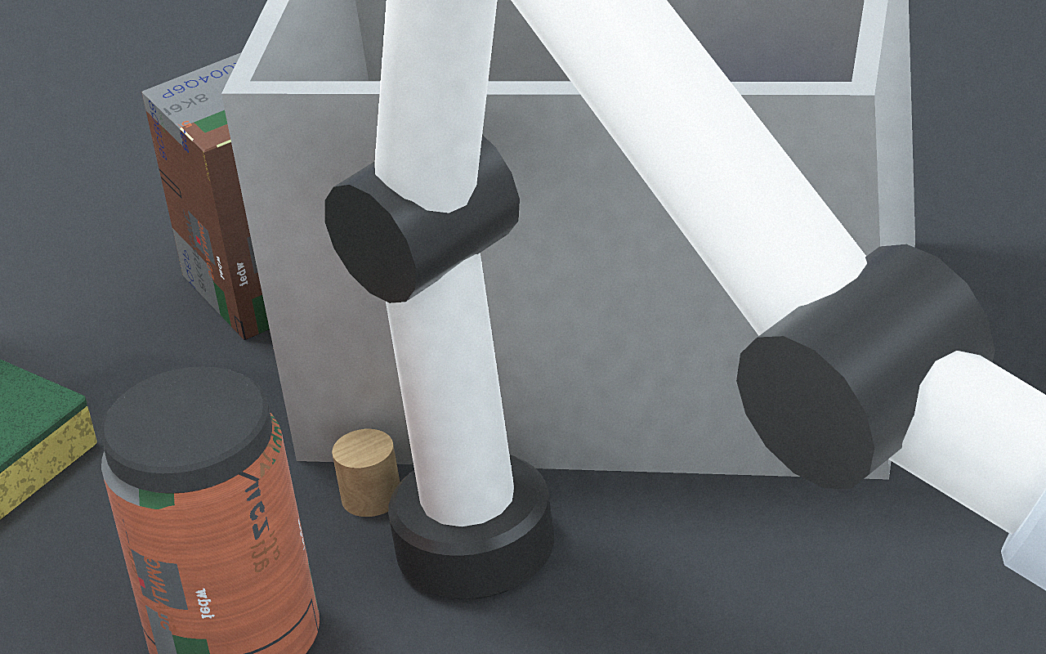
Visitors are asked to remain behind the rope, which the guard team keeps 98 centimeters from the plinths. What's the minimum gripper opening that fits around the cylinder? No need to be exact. about 3 centimeters
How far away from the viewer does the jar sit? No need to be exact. about 118 centimeters
